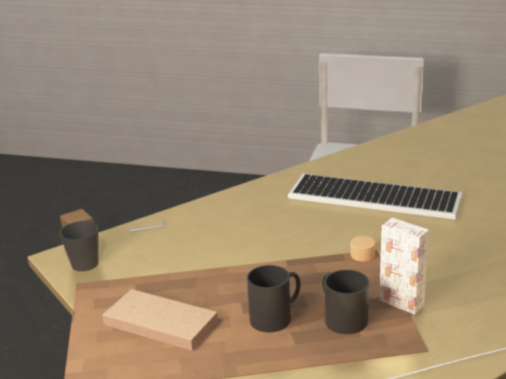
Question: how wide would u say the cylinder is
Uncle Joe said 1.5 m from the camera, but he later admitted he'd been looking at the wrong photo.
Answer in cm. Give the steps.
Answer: Distance ≈ 177.0 cm
Endpoints: (351, 248), (375, 248)
Size in the image = 375 - 351 = 24 px
Focal length ≈ 790 px
True size = distance * size in the image / focal length = 177.0 * 24 / 790 = 5.4 cm
